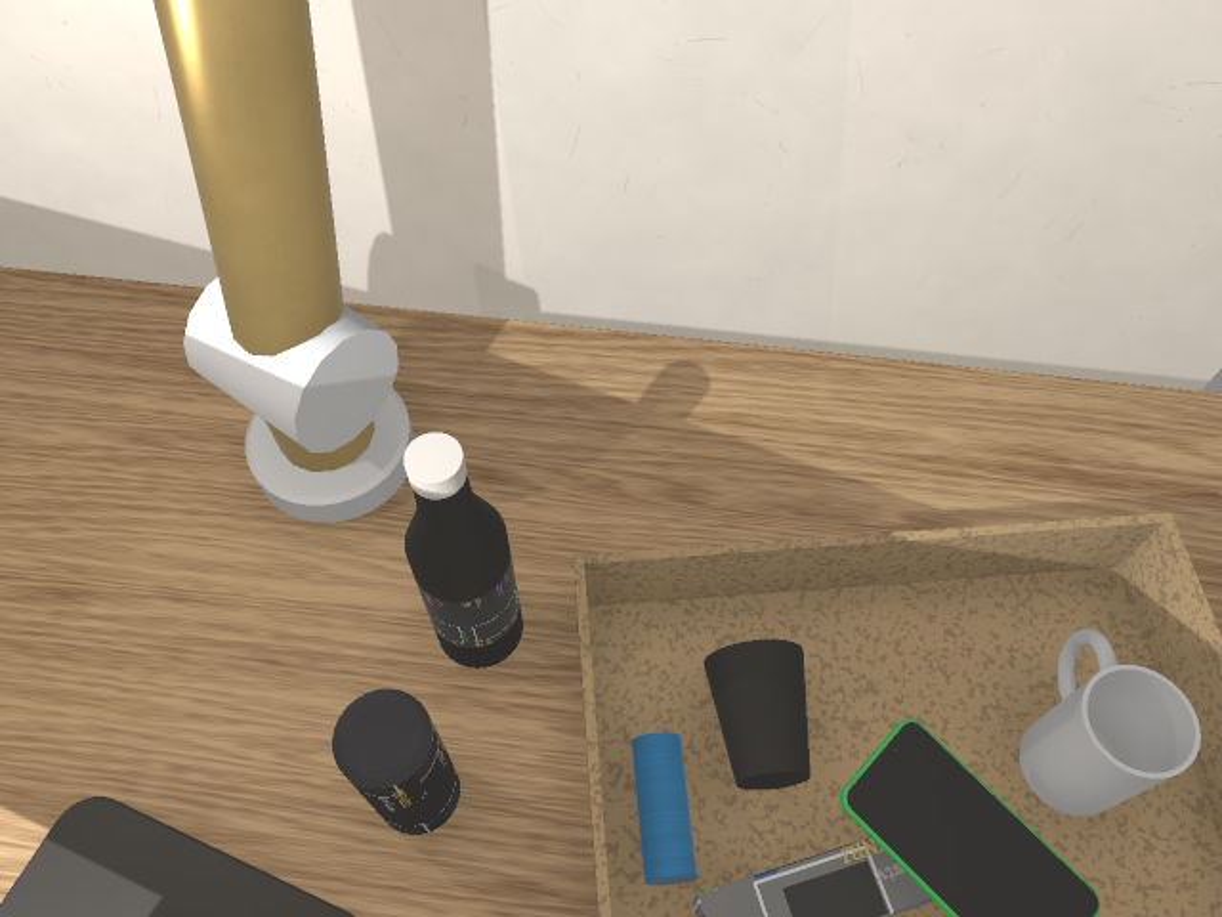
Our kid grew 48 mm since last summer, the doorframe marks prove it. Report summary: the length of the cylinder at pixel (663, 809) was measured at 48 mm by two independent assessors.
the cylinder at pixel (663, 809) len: 48 mm
